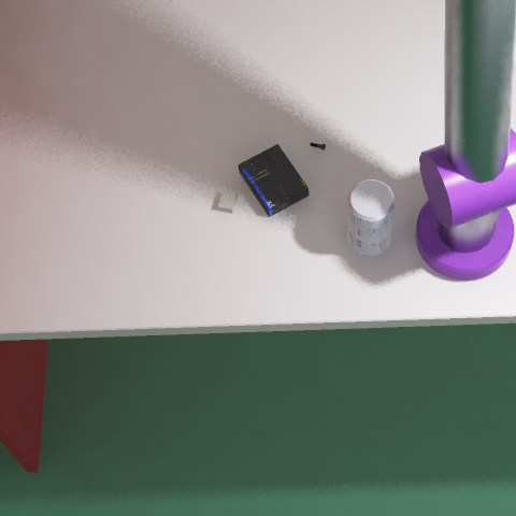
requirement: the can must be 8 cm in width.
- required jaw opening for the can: 6 cm
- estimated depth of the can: 168 cm
